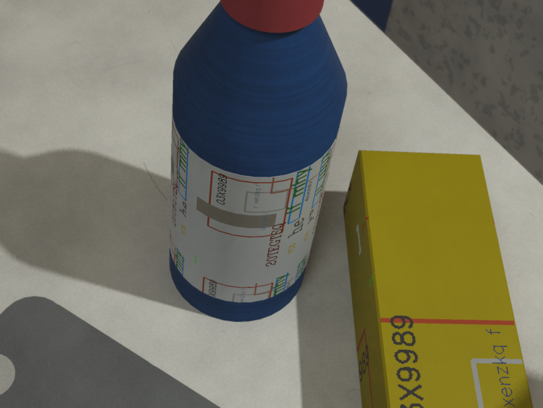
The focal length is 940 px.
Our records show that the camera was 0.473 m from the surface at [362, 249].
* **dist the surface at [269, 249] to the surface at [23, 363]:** 0.135 m.
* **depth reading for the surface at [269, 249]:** 0.433 m.
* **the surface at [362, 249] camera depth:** 0.473 m.
